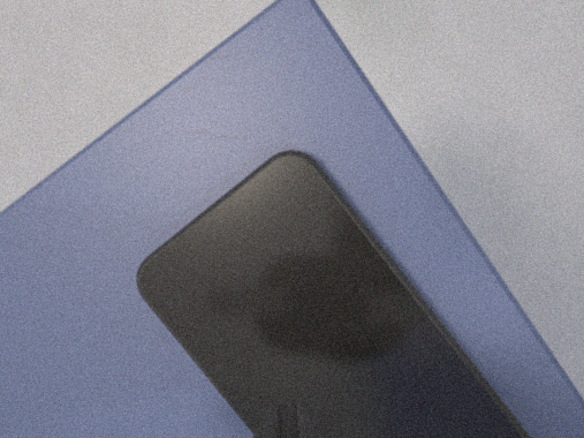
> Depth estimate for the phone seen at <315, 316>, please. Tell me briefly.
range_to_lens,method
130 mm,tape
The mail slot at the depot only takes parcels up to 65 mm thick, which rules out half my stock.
130 mm.
